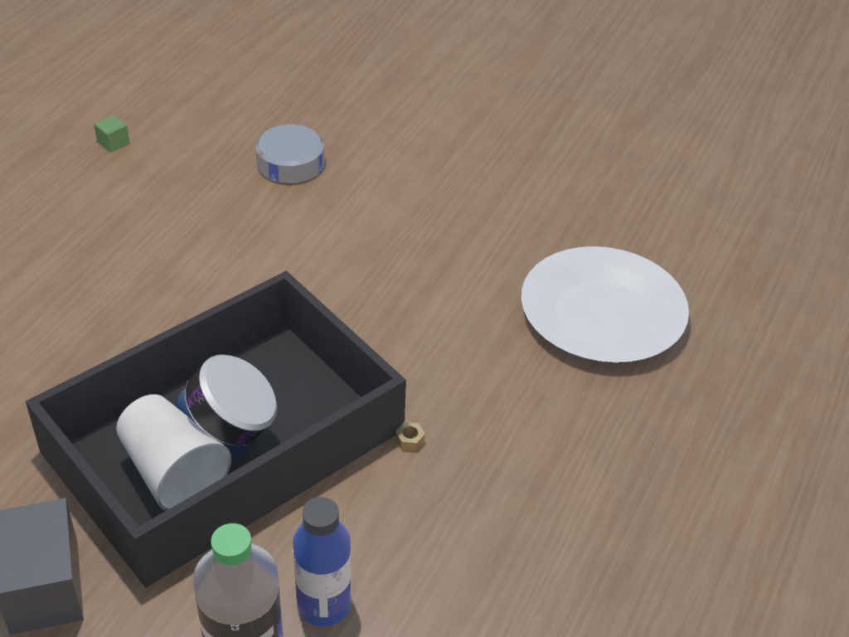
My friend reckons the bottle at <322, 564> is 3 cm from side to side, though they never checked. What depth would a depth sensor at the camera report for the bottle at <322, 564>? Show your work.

Actual size ~ 4.6 cm
Edges: (294, 561), (350, 561)
Apparent size = 350 - 294 = 56 px
Focal length ~ 1220 px
Distance from the camera = focal length * actual size / apparent size = 1220 * 4.6 / 56 = 100.2 cm
